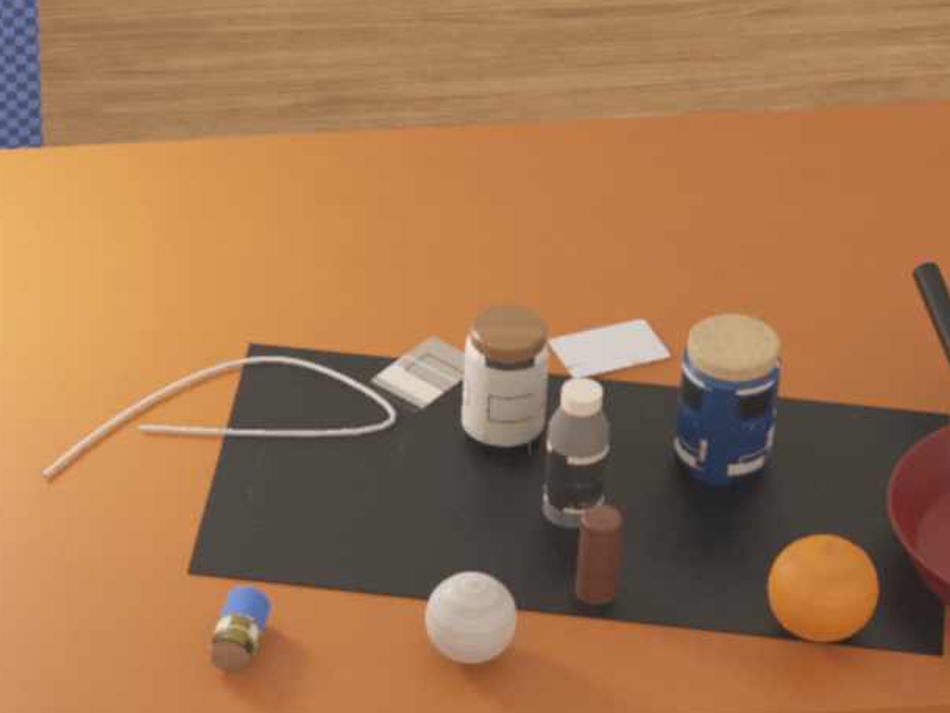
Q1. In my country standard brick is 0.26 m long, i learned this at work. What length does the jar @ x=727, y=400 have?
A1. approximately 0.13 m

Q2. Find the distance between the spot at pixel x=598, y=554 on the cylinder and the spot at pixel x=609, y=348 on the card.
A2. approximately 0.32 m

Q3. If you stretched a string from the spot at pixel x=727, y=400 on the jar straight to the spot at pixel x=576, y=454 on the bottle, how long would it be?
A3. approximately 0.13 m

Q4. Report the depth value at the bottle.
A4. approximately 2.8 m

